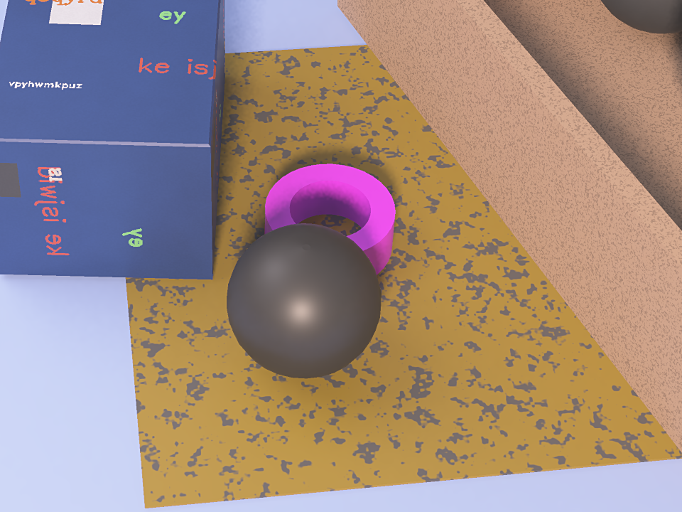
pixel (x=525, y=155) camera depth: 68.9 cm
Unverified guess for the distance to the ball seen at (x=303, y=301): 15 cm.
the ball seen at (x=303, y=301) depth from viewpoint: 62.3 cm
